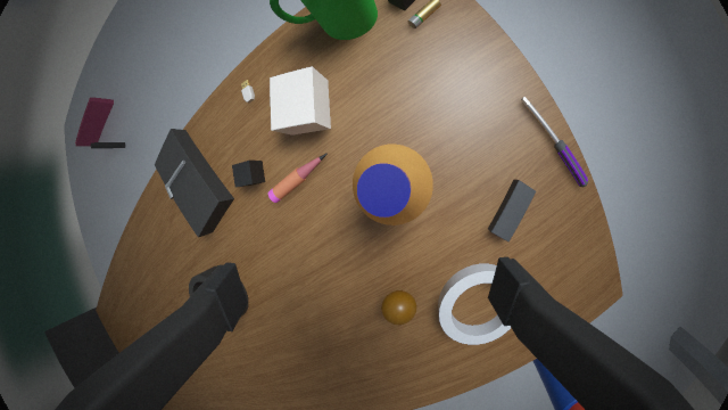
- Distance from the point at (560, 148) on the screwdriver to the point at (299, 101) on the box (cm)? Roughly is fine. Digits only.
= 30
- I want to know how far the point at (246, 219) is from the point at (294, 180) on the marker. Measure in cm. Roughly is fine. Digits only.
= 11
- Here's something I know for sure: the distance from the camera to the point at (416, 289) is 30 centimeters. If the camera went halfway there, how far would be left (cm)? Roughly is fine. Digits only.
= 15
